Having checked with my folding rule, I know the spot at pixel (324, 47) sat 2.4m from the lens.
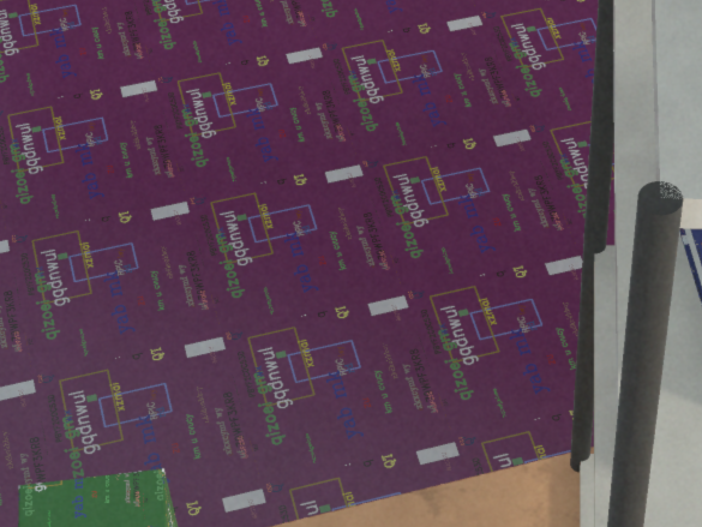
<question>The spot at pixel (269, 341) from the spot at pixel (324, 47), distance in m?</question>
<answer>0.5</answer>
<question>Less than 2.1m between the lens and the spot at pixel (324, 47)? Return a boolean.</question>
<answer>false</answer>
